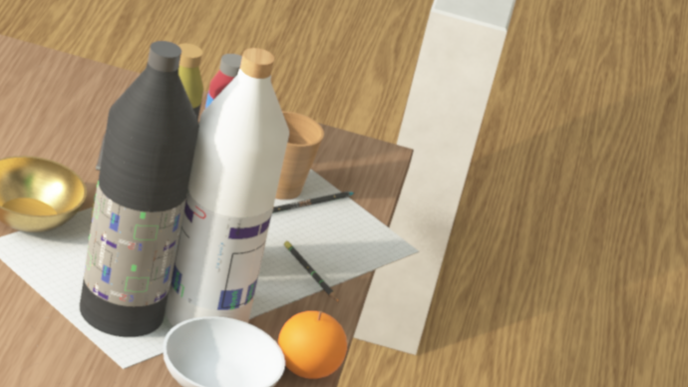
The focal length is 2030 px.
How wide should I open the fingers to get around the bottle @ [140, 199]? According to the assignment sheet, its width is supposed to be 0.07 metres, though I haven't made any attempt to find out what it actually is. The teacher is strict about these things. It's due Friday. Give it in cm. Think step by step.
Distance ≈ 196.7 cm
Endpoints: (98, 181), (185, 196)
Apparent size = √((185 − 98)² + (196 − 181)²) = 88 px
Real size = distance × apparent size / focal length = 196.7 × 88 / 2030 = 8.5 cm
